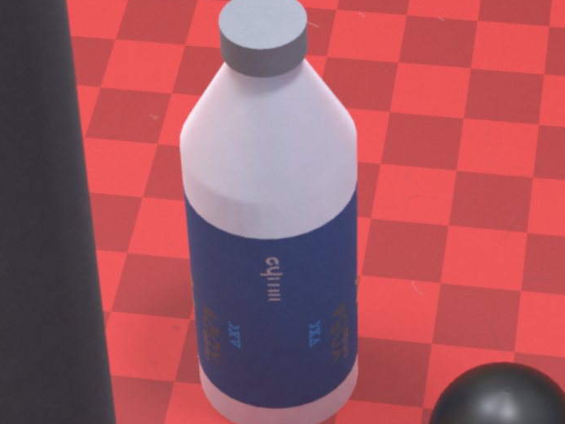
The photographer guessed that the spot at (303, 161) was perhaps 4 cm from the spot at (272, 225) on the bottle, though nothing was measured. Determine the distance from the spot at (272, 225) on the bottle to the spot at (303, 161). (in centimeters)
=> 2.7
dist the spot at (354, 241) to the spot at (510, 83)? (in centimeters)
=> 20.9
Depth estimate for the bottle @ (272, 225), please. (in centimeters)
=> 75
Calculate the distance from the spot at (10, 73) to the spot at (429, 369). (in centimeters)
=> 45.7
